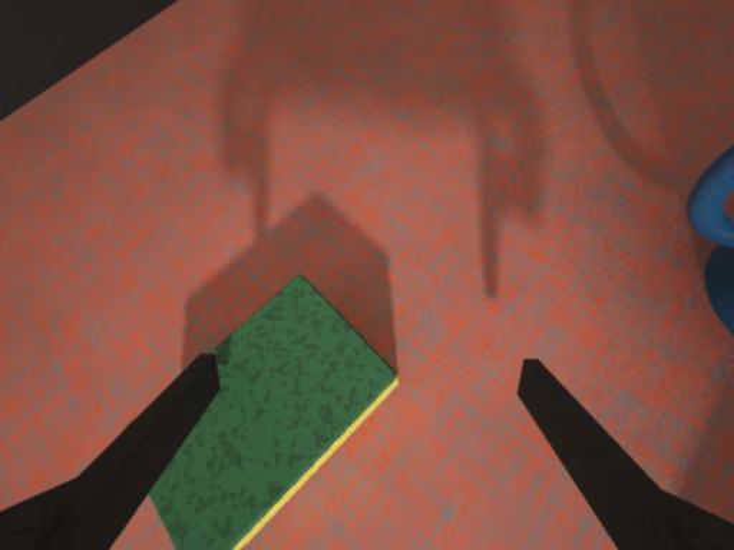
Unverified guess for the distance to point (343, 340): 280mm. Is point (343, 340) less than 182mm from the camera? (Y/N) Y
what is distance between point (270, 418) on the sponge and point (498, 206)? About 151mm
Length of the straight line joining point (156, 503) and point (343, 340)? About 83mm
